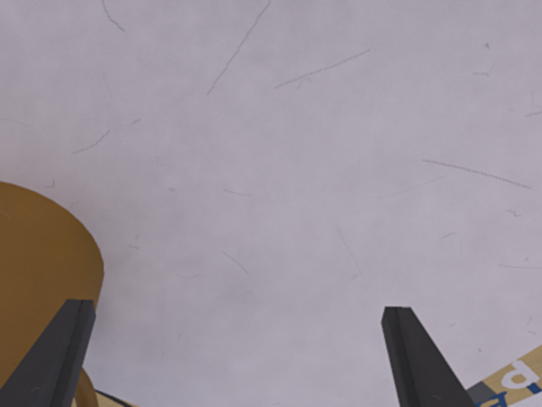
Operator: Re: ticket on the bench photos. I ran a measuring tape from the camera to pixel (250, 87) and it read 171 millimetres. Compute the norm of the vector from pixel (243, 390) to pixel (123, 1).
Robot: approx. 182 millimetres
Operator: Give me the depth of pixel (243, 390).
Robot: approx. 266 millimetres
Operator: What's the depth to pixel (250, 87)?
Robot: 171 millimetres
